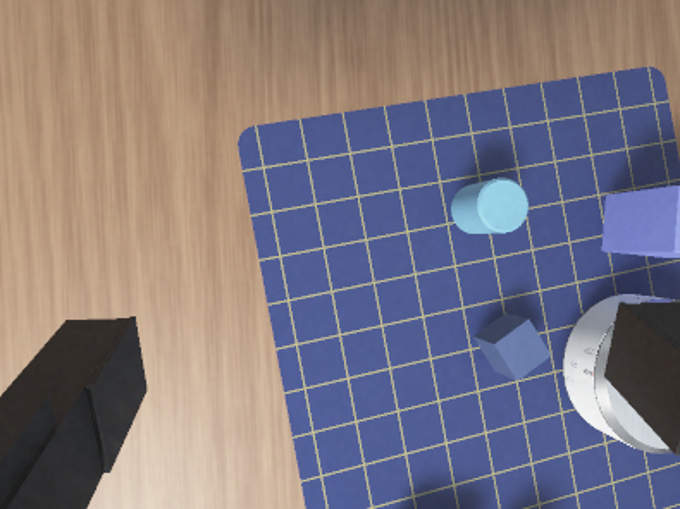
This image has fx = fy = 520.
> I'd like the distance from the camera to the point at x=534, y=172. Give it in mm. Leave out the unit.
313
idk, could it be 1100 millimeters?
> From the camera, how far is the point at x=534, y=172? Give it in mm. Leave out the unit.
313
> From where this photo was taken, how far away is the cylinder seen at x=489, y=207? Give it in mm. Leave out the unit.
270
